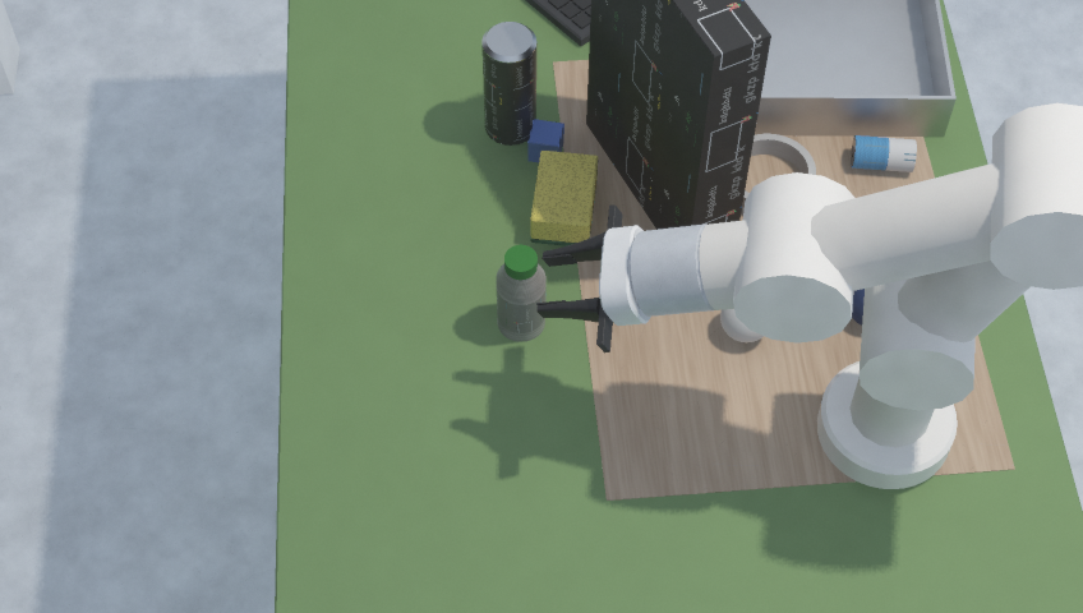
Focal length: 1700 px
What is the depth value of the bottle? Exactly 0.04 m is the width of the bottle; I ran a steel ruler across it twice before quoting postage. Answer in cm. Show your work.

Real size = 4.0 cm (from the question)
Opposite edges: (497, 293), (544, 293)
Size in the image = 544 - 497 = 47 px
Depth = focal length × real size / size in the image = 1700 × 4.0 / 47 = 144.7 cm
